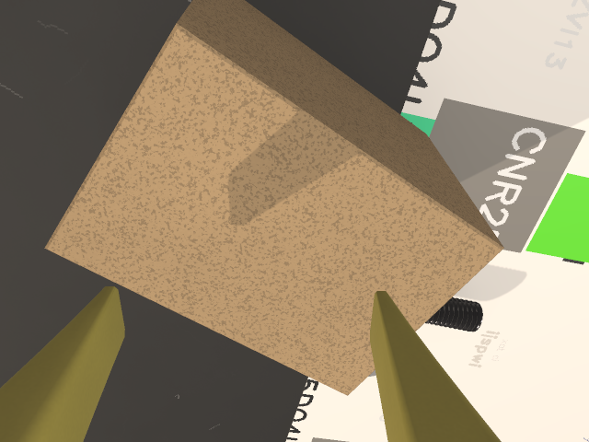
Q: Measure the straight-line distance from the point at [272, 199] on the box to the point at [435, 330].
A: 186 millimetres
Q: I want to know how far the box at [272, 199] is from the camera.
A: 150 millimetres
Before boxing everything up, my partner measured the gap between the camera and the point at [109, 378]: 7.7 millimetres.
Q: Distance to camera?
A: Roughly 310 millimetres. The 7.7 millimetres figure must have the wrong number or unit.
